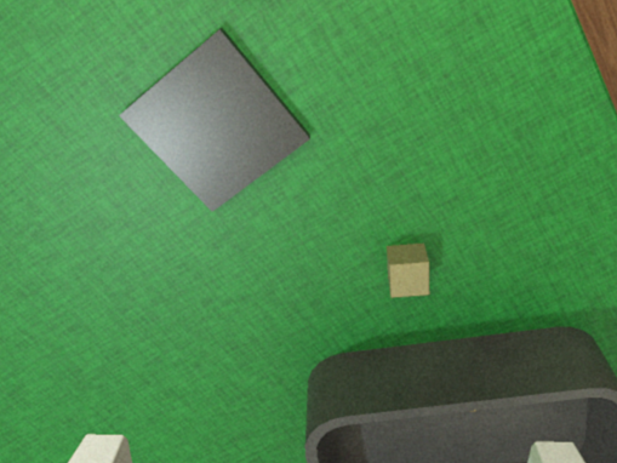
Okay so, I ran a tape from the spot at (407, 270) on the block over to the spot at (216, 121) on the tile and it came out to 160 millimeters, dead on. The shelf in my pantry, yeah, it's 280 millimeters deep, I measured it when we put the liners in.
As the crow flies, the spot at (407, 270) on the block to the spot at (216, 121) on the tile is 160 millimeters.
